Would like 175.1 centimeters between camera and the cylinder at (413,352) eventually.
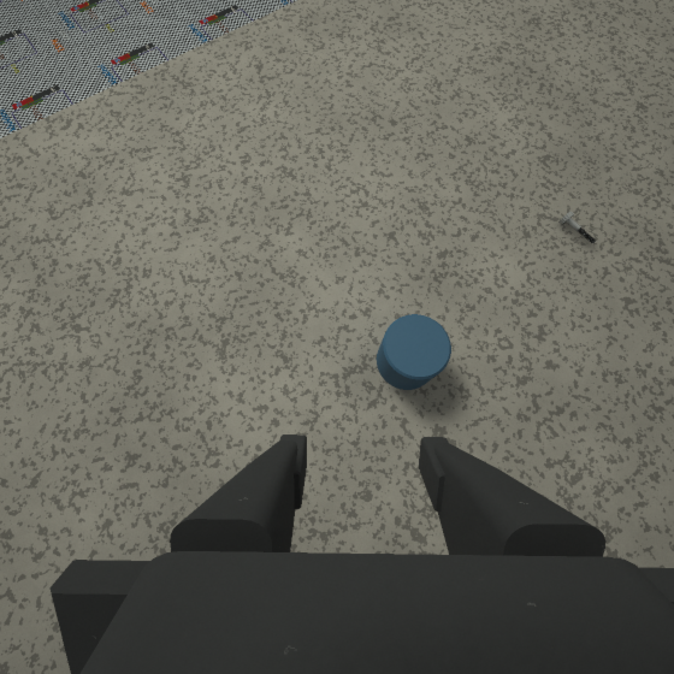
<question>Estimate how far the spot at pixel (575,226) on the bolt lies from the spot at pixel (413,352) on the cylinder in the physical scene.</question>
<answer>Approx. 16.3 centimeters</answer>
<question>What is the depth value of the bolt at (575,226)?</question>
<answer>Approx. 24 centimeters</answer>
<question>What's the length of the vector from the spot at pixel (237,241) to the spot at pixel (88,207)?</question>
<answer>Approx. 11.5 centimeters</answer>
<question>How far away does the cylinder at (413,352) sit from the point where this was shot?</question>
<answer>Approx. 18.1 centimeters</answer>
